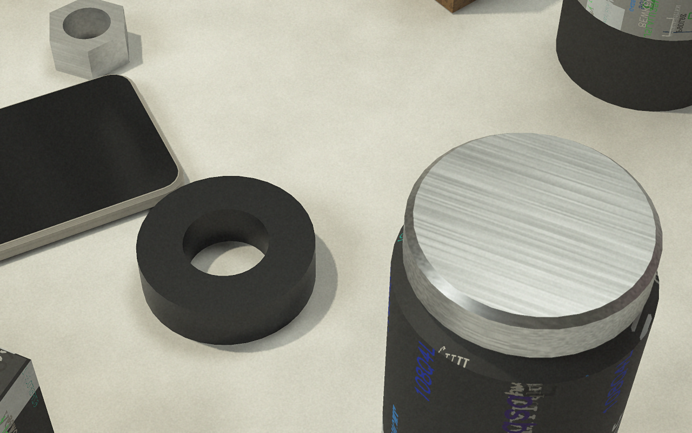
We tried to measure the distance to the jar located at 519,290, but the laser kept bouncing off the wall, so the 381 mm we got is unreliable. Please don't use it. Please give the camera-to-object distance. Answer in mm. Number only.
289
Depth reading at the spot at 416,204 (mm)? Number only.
306
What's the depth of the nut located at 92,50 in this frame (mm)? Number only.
543
